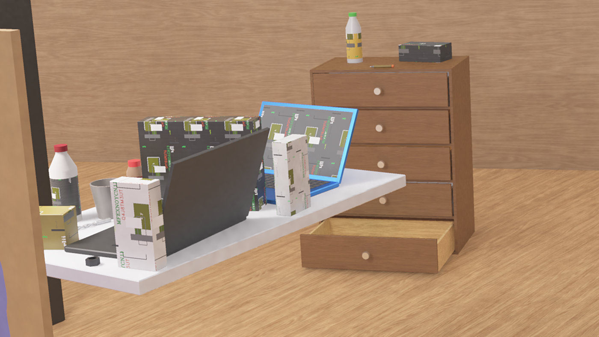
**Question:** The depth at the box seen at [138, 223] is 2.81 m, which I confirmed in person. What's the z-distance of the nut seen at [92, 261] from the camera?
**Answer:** about 2.88 m

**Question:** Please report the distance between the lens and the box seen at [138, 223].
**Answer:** 2.81 m

